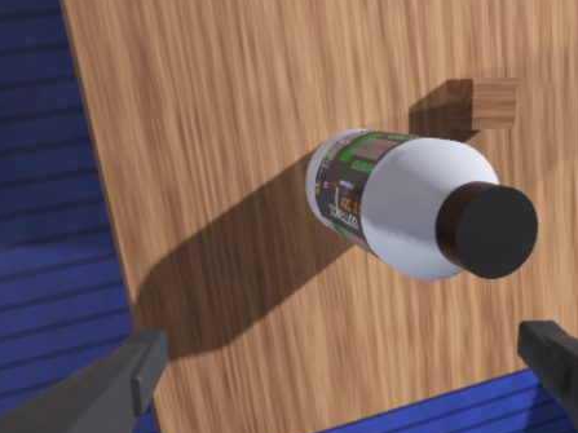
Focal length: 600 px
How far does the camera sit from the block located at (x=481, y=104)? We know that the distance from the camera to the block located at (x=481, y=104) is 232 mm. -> 232 mm
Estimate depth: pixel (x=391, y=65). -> 240 mm
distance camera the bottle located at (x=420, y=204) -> 164 mm
